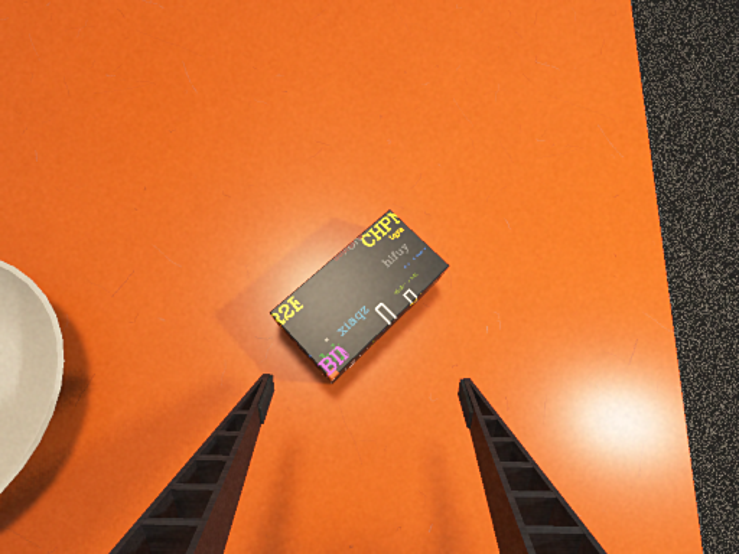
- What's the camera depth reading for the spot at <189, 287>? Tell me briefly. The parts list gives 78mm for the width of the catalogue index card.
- I'd say 268mm.
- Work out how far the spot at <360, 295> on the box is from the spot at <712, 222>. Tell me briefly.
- Estimated: 1712mm.
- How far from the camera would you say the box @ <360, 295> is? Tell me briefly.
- The box @ <360, 295> sits about 238mm away.
